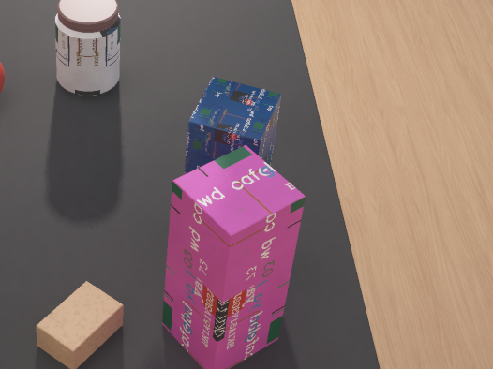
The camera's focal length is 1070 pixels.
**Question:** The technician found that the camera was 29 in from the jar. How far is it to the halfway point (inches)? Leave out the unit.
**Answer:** 14.5

